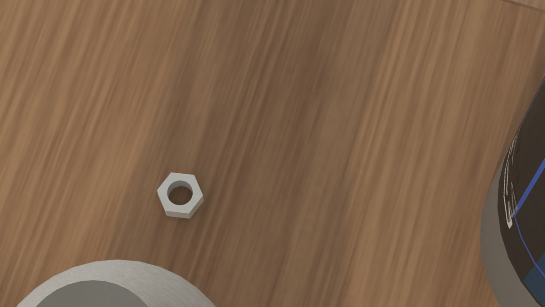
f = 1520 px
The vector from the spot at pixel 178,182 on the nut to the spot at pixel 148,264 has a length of 11.9 centimetres.
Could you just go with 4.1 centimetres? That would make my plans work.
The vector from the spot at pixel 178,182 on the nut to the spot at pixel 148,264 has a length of 11.9 centimetres.
